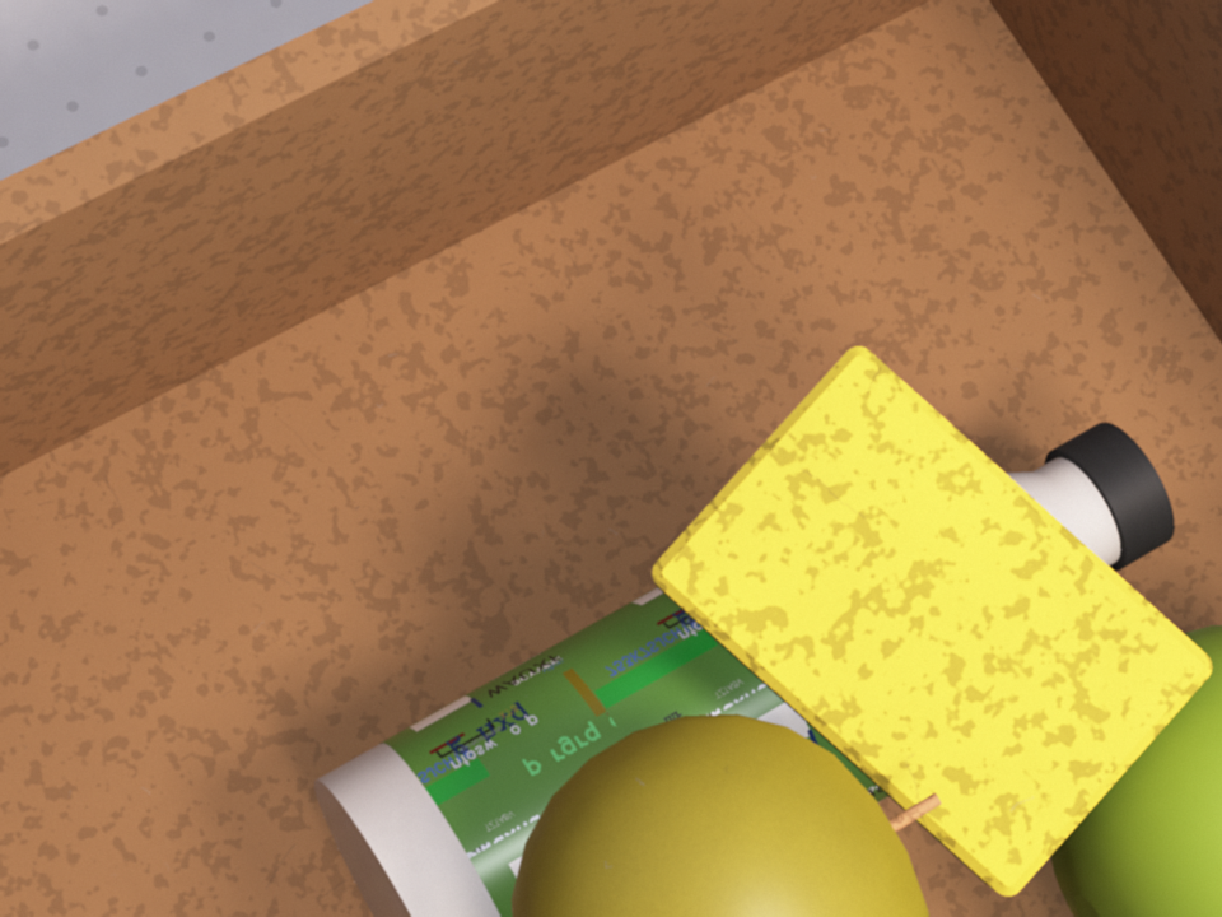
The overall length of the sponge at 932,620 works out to 9.3 cm.
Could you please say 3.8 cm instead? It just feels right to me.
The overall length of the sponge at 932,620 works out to 9.3 cm.
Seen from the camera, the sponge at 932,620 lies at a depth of 59 cm.
